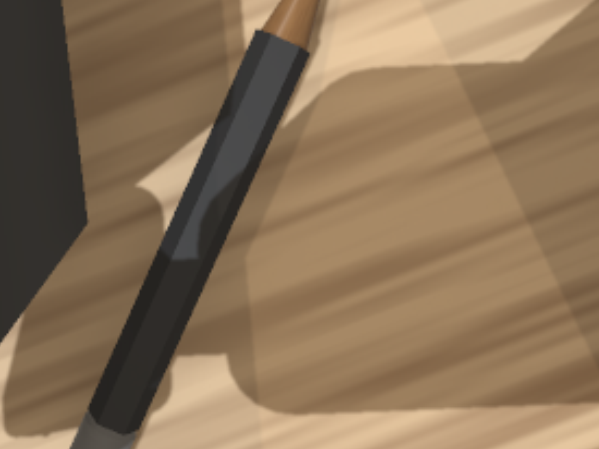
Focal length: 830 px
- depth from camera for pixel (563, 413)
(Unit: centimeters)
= 15
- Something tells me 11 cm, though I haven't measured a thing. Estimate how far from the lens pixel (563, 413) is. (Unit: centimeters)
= 15
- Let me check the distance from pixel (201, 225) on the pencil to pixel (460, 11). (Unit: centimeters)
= 5
